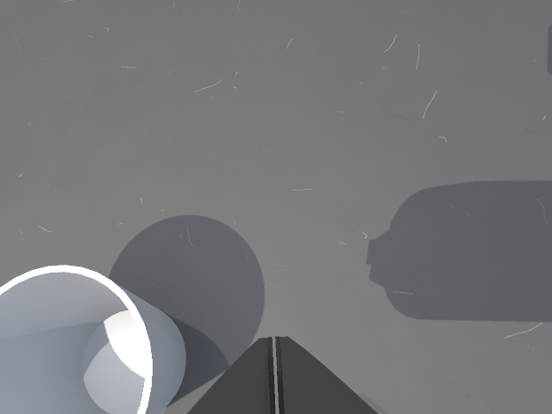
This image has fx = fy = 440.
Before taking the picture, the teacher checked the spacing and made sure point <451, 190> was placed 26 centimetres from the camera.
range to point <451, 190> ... 26 centimetres
